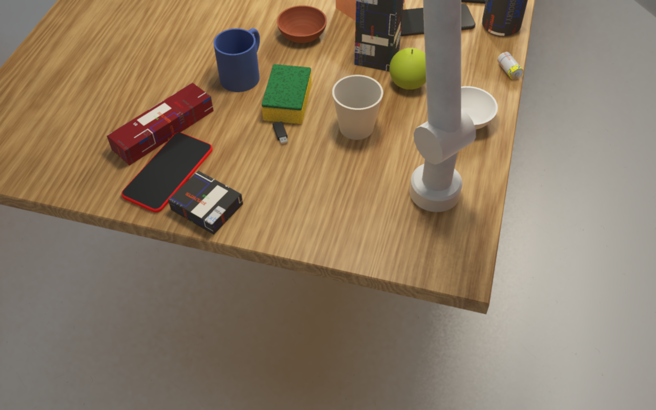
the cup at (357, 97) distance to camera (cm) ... 121
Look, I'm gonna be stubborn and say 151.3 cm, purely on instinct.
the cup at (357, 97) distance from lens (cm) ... 121
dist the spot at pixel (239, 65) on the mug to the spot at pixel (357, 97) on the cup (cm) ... 21.5
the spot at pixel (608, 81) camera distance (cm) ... 220.2
